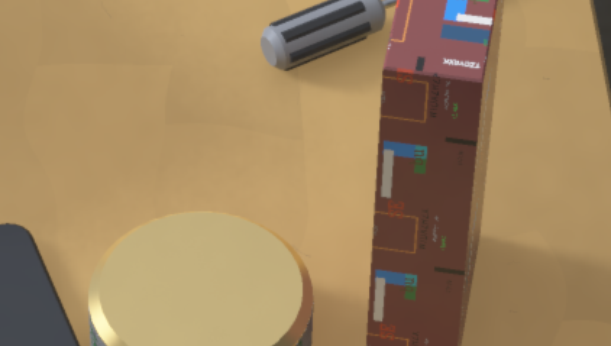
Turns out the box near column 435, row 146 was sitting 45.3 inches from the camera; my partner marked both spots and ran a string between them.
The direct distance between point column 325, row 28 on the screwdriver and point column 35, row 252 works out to 7.4 inches.
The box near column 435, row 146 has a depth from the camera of 45.3 inches.
